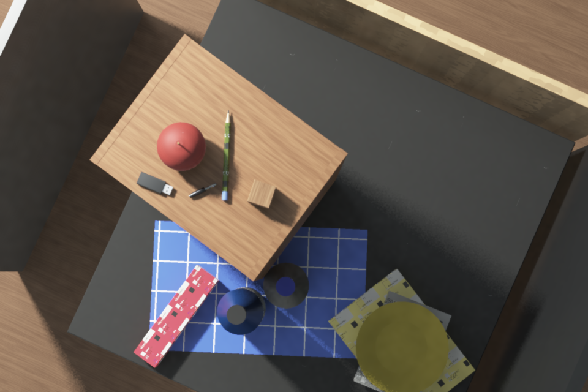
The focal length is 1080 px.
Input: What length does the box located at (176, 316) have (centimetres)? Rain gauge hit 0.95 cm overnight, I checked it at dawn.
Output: 19 centimetres
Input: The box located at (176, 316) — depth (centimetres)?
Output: 194 centimetres
